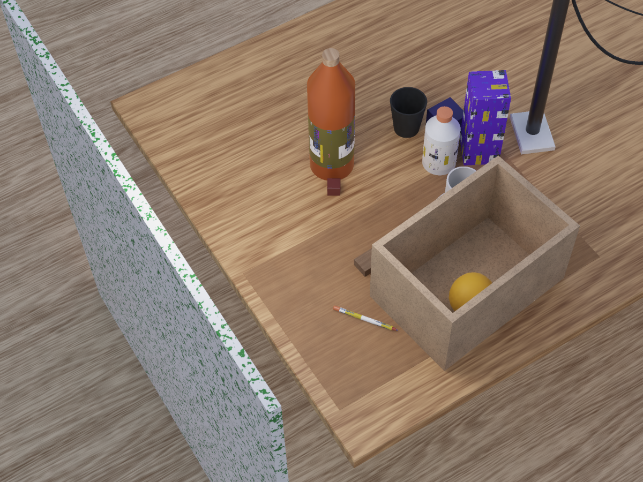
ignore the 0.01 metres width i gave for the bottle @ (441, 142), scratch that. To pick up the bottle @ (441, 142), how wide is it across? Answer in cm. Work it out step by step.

Depth ≈ 214.2 cm
Endpoints: (424, 138), (458, 142)
Size in pixels = √((458 - 424)² + (142 - 138)²) = 34 px
Focal length ≈ 1130 px
Physical size = depth × size in pixels / focal length = 214.2 × 34 / 1130 = 6.4 cm
